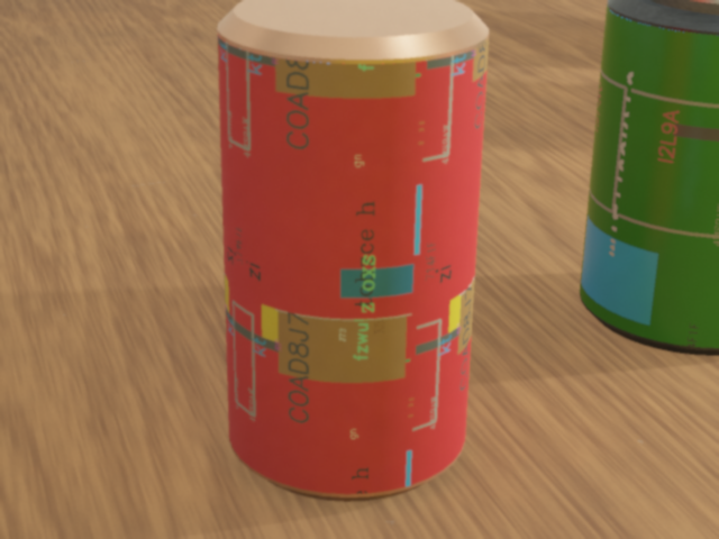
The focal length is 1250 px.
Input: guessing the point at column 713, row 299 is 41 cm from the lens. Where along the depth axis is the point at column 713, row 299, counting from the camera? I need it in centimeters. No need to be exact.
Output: 39 cm
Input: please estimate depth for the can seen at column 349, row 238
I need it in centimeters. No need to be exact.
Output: 29 cm
